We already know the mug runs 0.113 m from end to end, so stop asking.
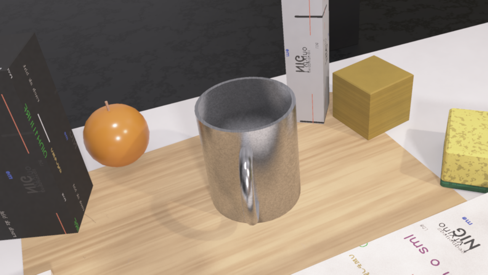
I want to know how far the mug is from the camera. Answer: about 0.341 m
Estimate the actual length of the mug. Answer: 0.113 m
